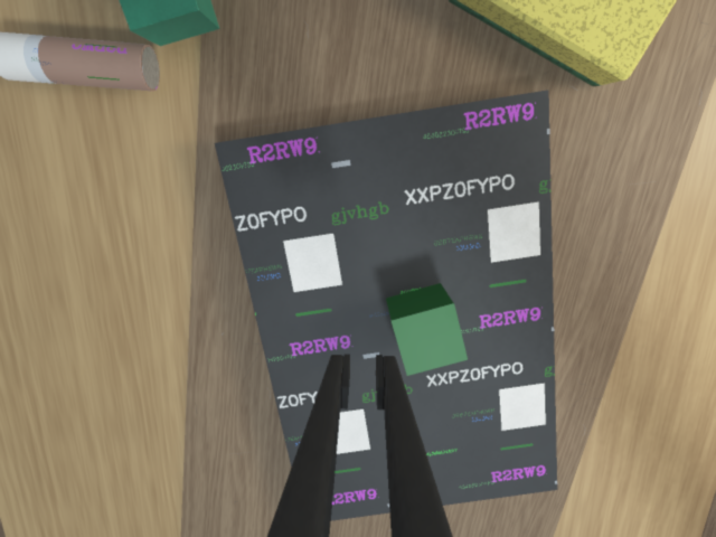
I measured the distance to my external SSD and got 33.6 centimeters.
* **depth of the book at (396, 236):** 22.9 centimeters
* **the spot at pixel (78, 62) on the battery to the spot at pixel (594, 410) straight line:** 35.3 centimeters
